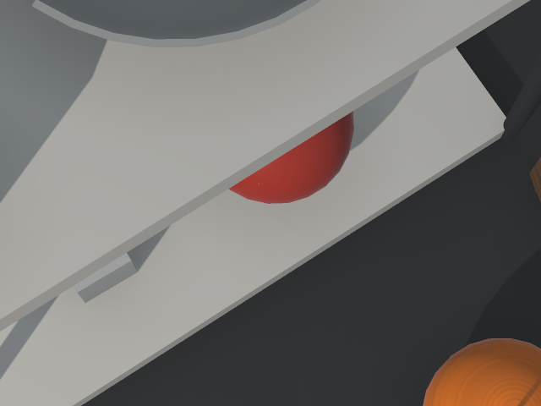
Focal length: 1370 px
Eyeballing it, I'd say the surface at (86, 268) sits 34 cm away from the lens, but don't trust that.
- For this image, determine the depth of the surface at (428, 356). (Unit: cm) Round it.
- 75 cm
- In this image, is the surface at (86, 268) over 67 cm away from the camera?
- No
